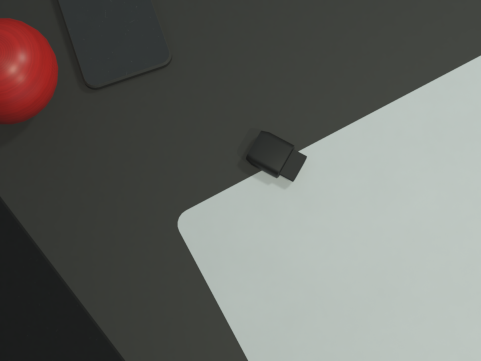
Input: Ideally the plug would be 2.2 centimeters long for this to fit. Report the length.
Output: ~4.3 centimeters
